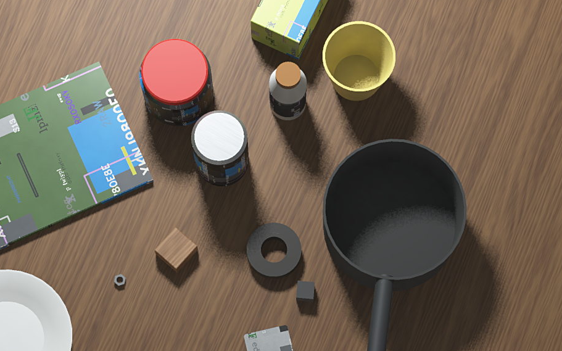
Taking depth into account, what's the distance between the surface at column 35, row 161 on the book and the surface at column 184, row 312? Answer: 0.26 m.
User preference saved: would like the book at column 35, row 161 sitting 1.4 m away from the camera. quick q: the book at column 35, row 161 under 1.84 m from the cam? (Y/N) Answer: N.
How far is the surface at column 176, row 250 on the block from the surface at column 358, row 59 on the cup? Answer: 0.33 m.
